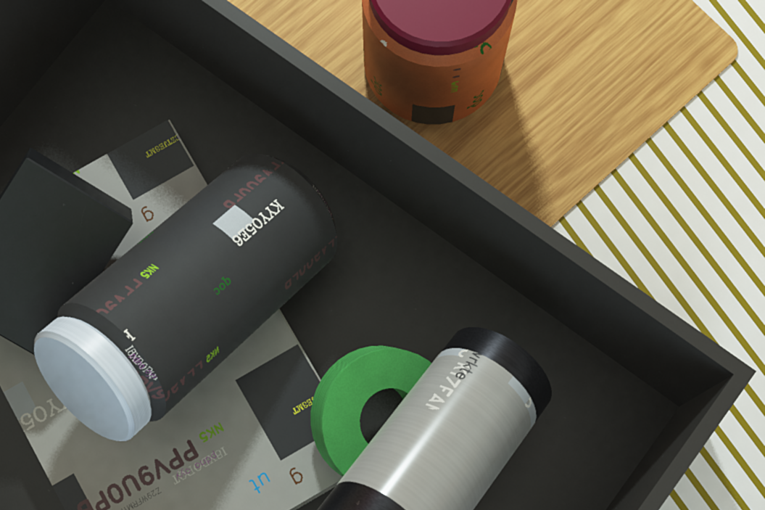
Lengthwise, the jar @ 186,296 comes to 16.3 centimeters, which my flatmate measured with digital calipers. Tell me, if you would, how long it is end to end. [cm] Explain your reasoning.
True size = 16.3 cm (from the question)
Answer: 16.3 cm
